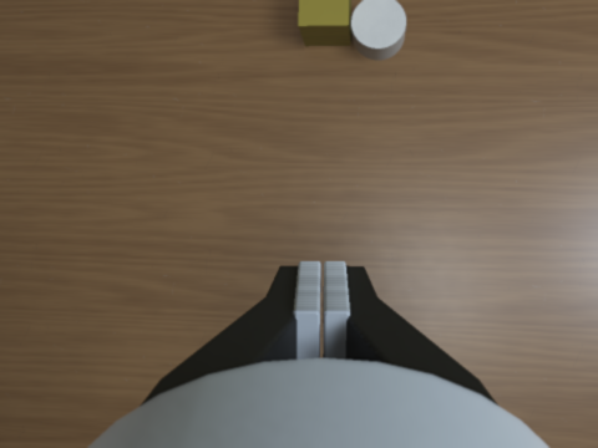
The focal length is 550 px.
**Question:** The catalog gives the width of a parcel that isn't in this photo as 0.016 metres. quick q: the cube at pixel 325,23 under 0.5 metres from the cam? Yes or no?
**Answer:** Yes.

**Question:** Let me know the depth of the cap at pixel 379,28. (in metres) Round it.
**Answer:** 0.44 metres.

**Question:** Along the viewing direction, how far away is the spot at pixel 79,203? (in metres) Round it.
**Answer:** 0.49 metres.

